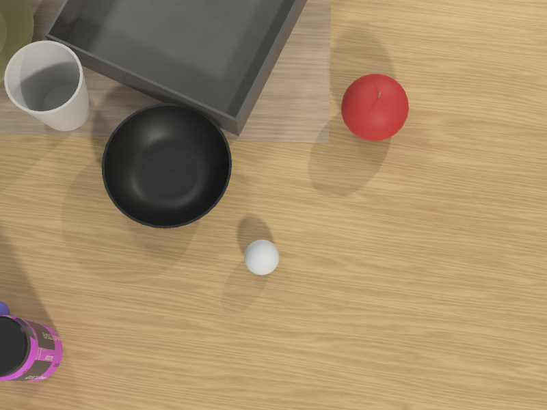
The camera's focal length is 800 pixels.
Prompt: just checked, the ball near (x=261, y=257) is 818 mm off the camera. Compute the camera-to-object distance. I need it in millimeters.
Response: 818 mm.

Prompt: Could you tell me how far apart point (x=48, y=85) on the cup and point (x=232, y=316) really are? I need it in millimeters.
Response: Around 323 mm.

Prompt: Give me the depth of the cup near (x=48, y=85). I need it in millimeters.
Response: Around 882 mm.

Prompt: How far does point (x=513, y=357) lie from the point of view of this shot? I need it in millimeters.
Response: Around 831 mm.

